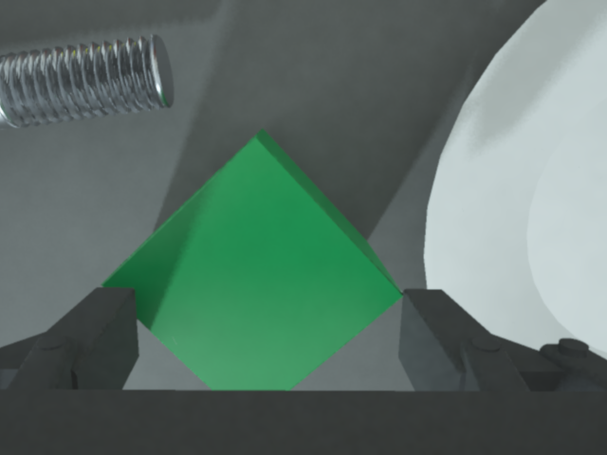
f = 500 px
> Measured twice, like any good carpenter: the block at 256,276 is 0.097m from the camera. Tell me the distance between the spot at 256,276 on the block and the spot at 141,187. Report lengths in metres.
0.055
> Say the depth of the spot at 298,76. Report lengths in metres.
0.13
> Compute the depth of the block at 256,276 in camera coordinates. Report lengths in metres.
0.097
